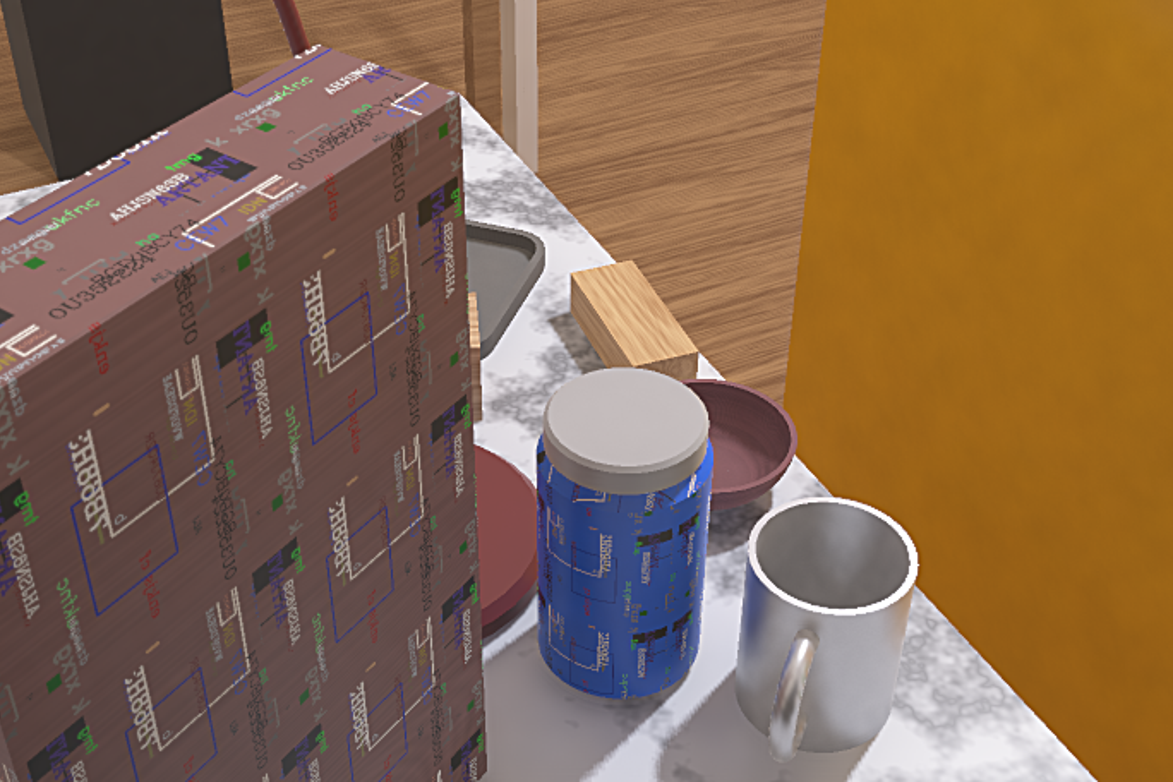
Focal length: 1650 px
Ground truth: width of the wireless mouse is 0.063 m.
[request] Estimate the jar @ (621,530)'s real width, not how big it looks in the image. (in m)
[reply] 0.07
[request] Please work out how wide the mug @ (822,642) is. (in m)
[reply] 0.065
